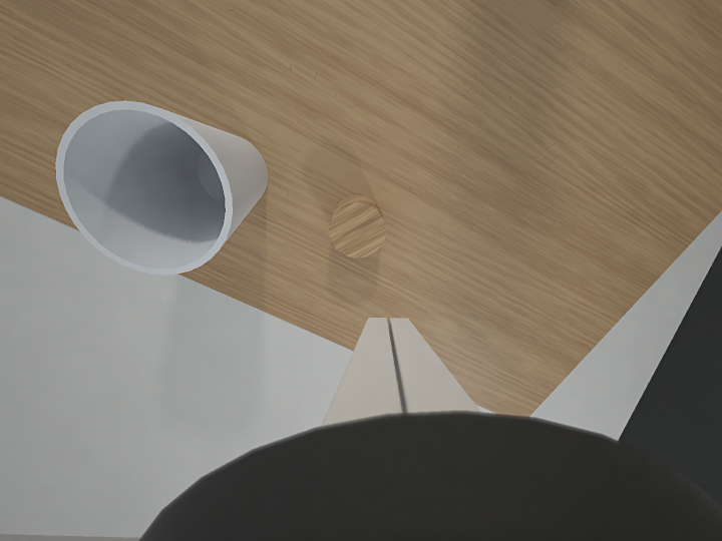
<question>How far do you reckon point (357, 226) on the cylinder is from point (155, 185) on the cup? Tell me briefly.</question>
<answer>12cm</answer>
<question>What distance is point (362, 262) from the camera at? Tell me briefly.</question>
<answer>Roughly 25.9cm.</answer>
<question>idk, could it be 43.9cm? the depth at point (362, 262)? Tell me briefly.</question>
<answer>Depth: 25.9cm.</answer>
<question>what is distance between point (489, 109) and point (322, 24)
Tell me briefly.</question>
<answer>Roughly 11.8cm.</answer>
